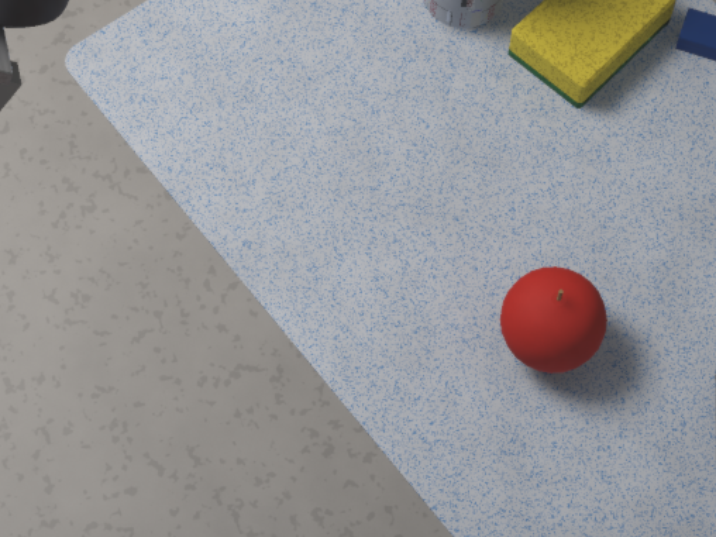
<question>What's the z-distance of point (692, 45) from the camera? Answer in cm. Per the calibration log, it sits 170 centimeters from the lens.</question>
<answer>170 cm</answer>
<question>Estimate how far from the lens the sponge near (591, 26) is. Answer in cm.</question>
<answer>167.5 cm</answer>
